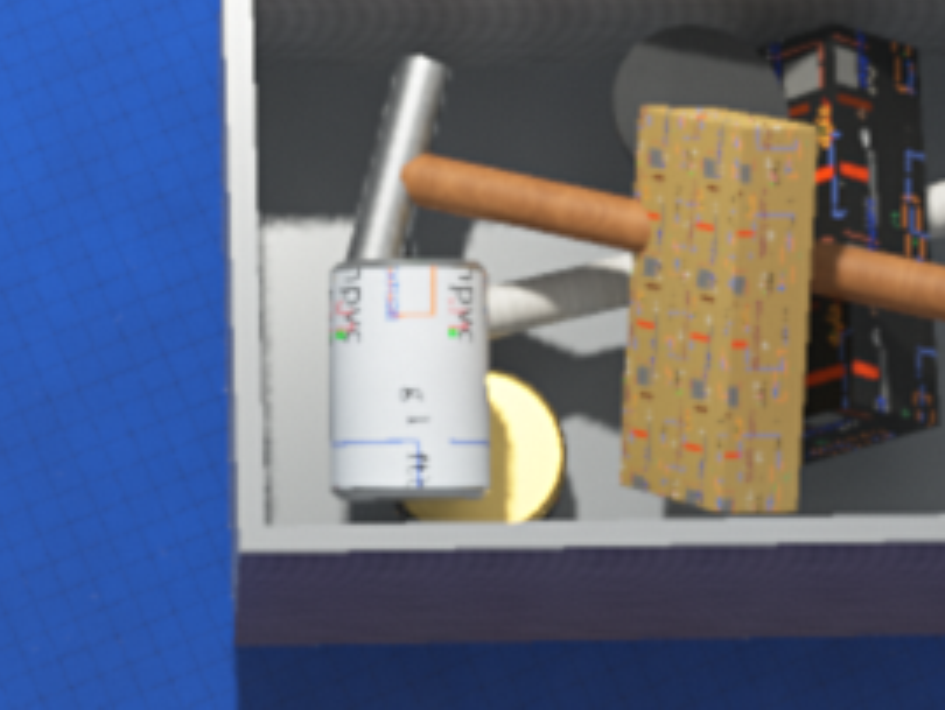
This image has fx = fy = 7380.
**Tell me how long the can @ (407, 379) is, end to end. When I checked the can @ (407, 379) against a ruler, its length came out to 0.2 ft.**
0.2 ft

